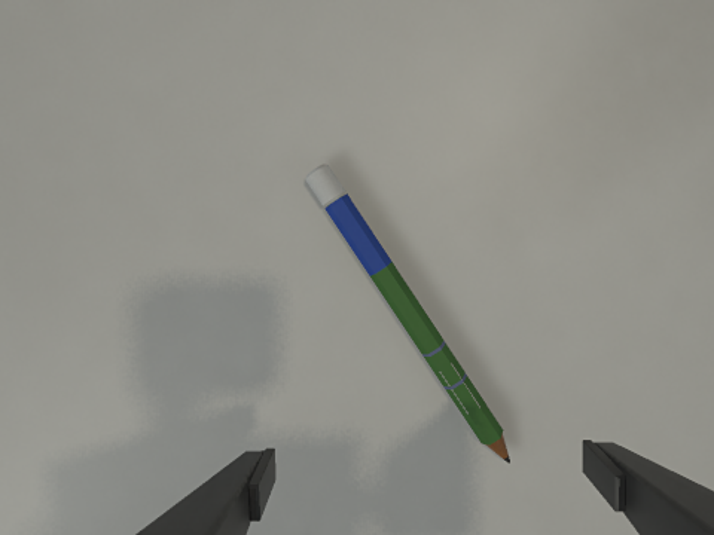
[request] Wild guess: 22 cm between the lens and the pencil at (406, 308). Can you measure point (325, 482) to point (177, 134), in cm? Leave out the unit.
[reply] 13.7
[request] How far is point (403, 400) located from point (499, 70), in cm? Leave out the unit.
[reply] 12.1
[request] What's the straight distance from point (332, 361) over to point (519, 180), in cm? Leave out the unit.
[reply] 9.3
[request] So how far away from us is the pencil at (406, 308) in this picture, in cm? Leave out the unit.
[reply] 17.2
